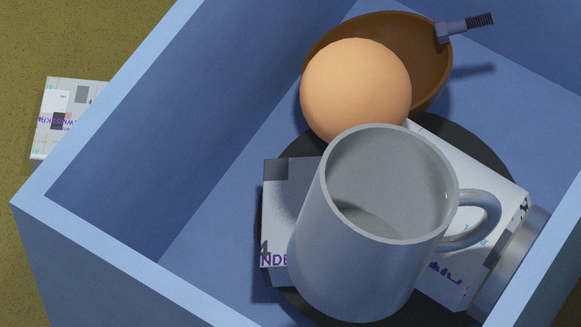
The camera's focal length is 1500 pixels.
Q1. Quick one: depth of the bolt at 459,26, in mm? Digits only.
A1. 1003

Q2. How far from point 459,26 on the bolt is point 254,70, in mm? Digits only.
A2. 141

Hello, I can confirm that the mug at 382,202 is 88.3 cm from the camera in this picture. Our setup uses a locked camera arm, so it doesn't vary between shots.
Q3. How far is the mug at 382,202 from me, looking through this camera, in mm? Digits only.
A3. 883

